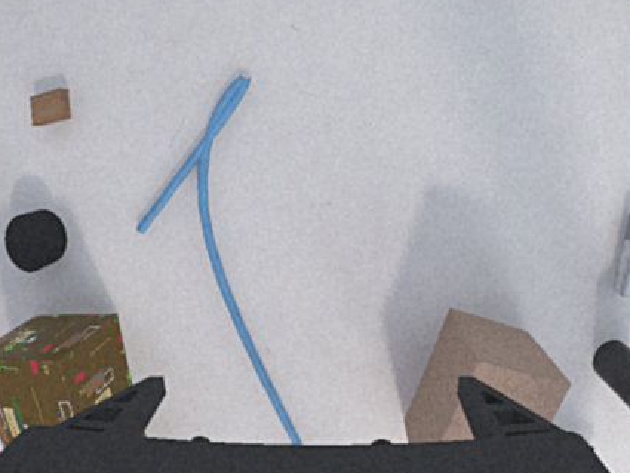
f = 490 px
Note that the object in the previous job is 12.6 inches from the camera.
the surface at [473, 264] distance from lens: 10.6 inches
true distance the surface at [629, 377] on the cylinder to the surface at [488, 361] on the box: 4.2 inches
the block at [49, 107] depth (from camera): 10.2 inches
